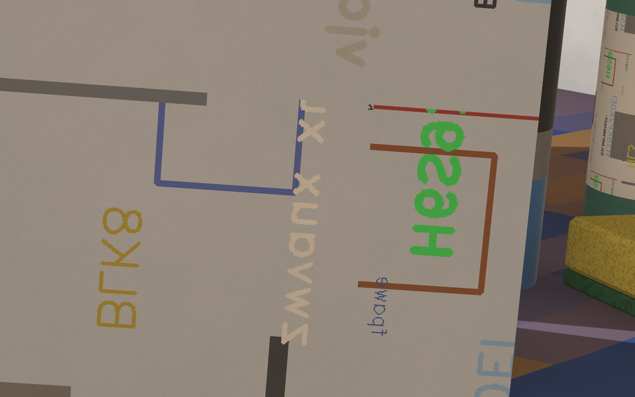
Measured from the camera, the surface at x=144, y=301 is 389 mm away.
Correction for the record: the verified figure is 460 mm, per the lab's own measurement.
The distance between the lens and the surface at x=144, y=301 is 460 mm.
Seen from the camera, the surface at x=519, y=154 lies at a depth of 457 mm.
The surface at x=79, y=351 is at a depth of 462 mm.
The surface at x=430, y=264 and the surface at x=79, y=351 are 86 mm apart.
